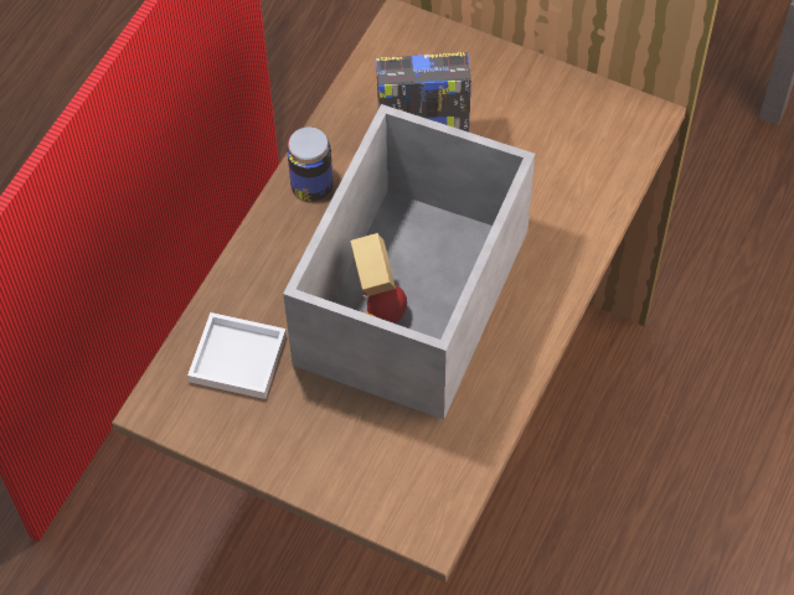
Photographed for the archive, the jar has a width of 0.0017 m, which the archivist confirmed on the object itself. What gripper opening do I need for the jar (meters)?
I think there's been a mix-up: it looks like 0.07 m, not 0.0017 m.
